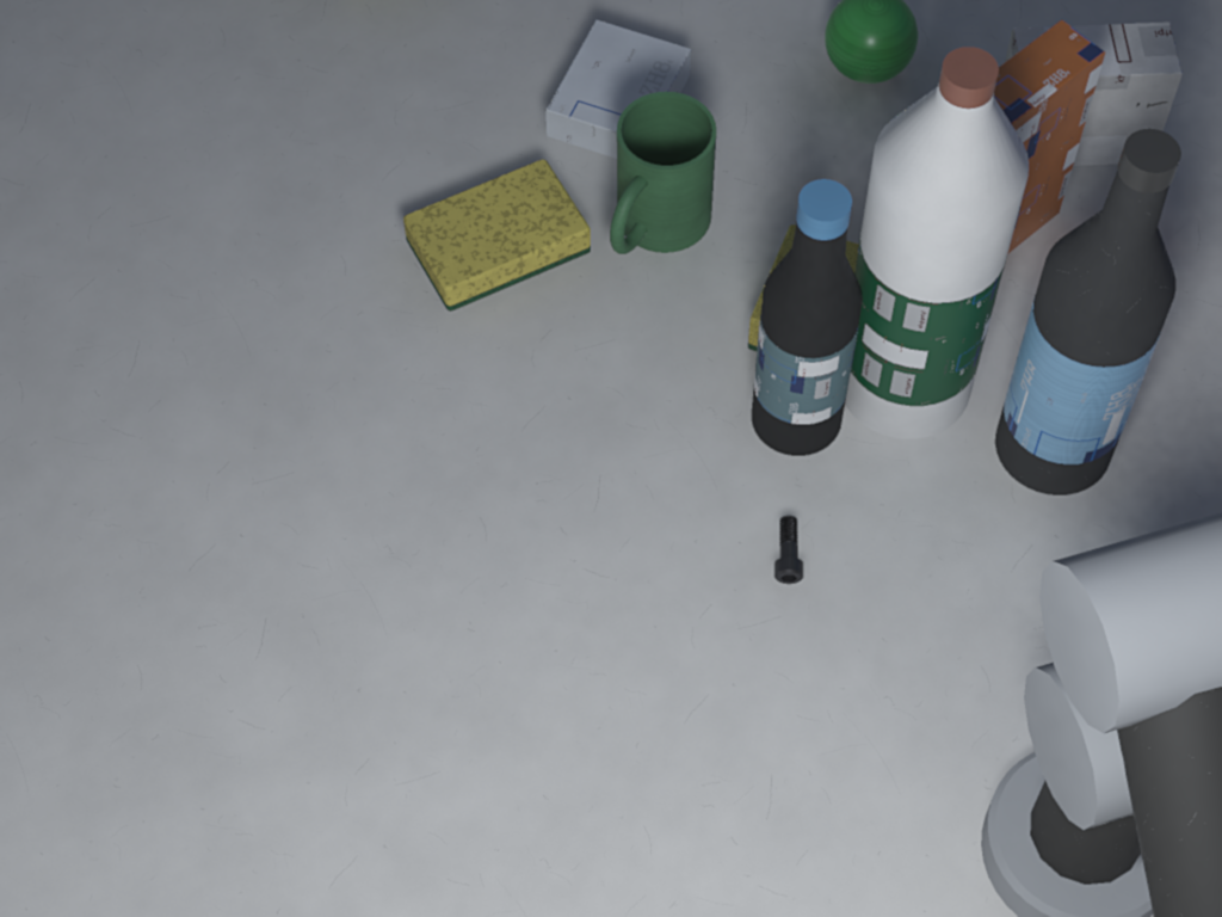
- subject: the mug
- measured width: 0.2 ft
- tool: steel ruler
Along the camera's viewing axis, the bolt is 4.2 ft out.
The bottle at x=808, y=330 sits 3.9 ft from the camera.
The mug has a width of 0.2 ft.
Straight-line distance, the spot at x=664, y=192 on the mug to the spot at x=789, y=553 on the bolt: 0.8 ft.
